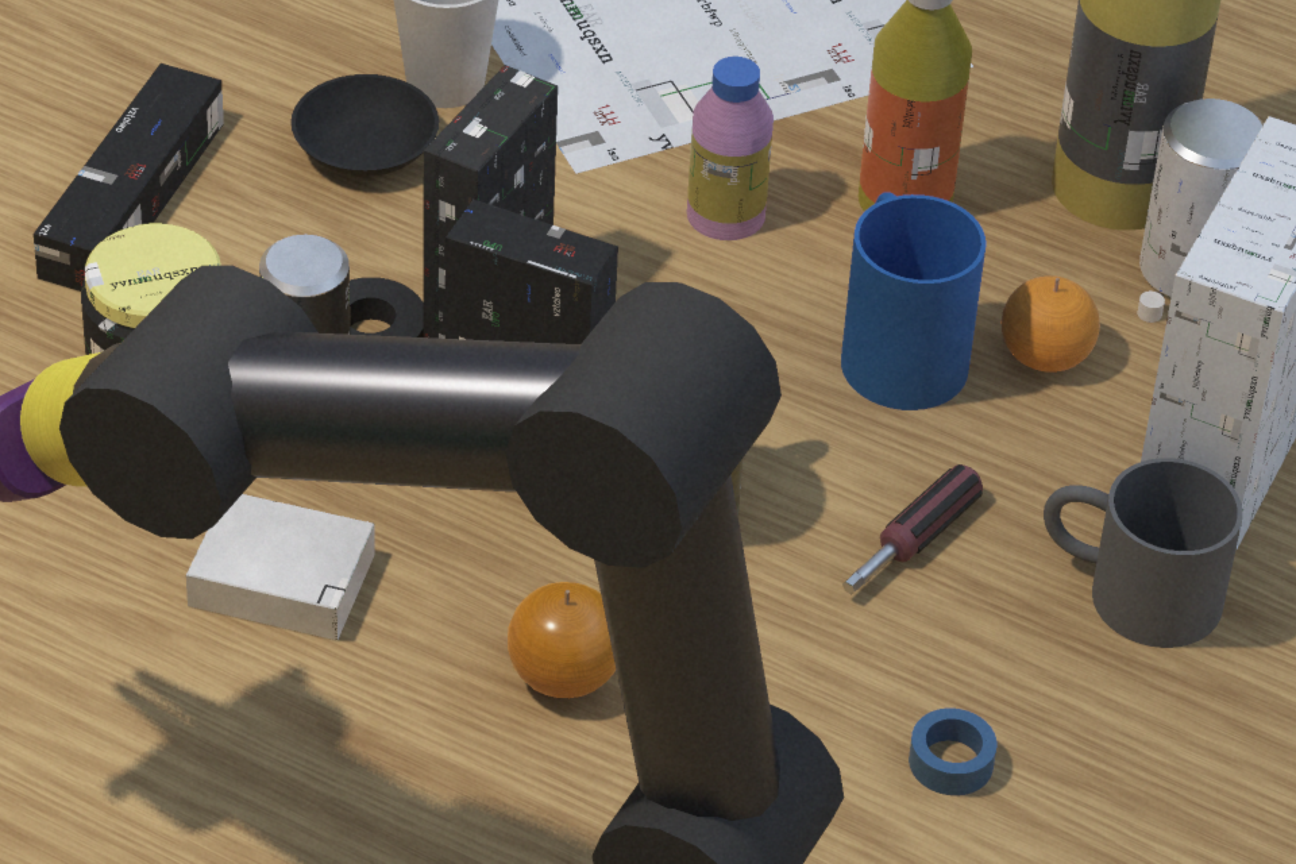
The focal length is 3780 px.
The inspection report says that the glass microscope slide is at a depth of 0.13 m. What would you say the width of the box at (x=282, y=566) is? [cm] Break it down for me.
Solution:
Depth ≈ 219.6 cm
Endpoints: (199, 546), (360, 583)
Apparent span = √((360 − 199)² + (583 − 546)²) = 165 px
Physical span = depth × apparent span / focal length = 219.6 × 165 / 3780 = 9.6 cm
